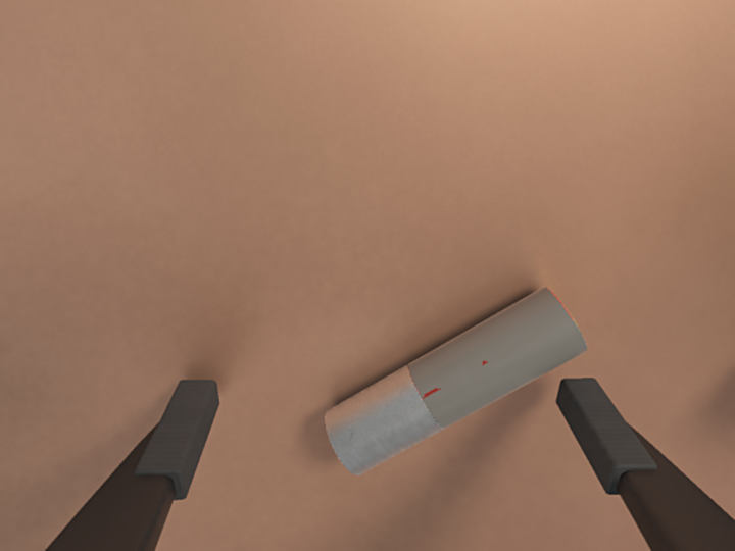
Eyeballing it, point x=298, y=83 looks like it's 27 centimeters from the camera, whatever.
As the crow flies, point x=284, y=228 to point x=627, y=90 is 8.1 centimeters.
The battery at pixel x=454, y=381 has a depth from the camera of 11.7 centimeters.
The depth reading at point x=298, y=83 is 9.9 centimeters.
